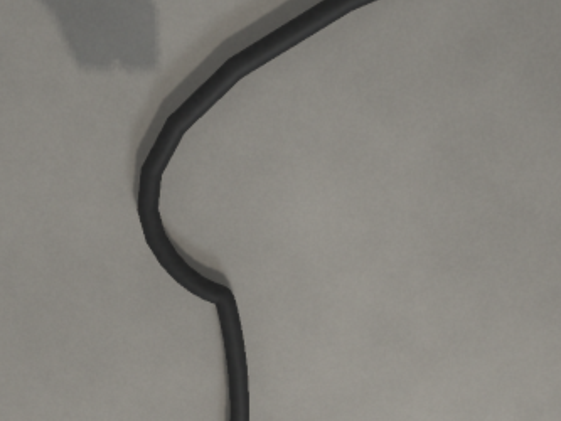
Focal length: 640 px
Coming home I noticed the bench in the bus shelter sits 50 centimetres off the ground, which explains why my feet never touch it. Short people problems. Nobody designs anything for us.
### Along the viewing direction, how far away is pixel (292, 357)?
19.2 centimetres

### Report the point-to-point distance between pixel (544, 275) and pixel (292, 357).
7.7 centimetres

